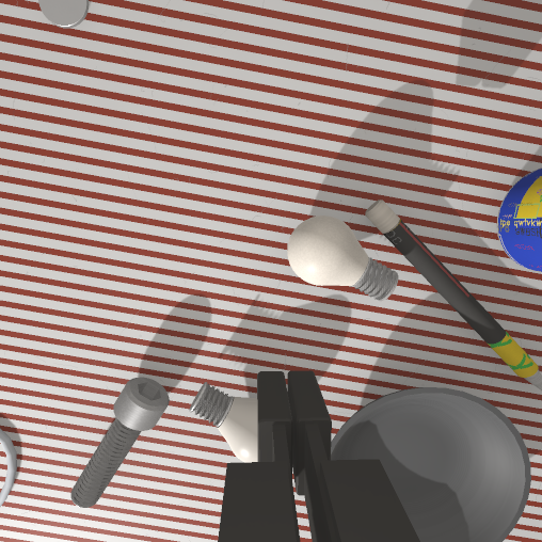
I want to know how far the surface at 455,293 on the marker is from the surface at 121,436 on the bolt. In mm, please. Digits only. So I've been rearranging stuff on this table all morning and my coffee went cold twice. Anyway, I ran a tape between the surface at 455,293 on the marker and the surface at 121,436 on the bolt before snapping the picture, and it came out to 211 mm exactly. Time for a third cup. 211
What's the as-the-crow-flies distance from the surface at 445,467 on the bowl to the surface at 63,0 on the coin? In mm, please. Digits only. 356
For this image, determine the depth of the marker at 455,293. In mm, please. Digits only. 193
